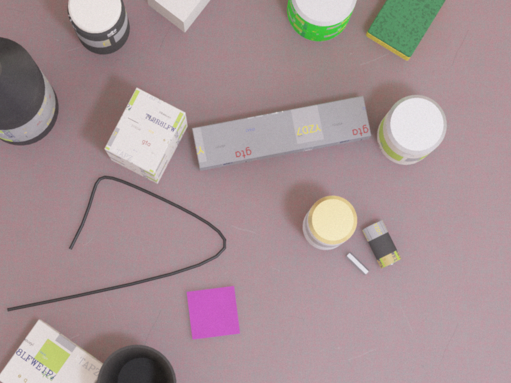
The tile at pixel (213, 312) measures 0.05 m across.
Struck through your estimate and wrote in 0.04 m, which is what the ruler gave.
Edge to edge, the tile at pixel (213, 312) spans 0.04 m.
